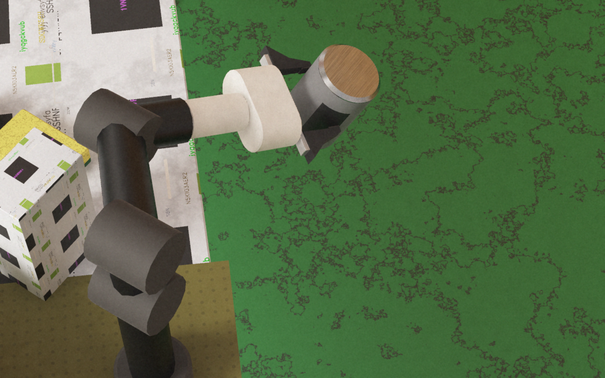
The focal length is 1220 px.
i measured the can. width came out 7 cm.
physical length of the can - 10 cm
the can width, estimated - 7 cm
